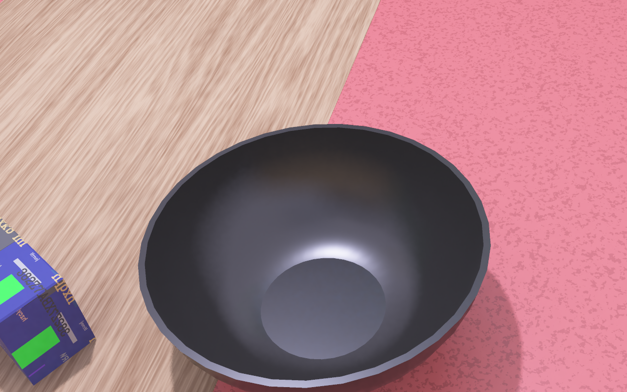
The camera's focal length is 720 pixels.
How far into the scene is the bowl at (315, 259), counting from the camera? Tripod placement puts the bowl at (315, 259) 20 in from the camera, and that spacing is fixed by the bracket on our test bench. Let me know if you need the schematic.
20 in

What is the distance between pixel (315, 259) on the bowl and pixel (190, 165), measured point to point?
roughly 6.3 in

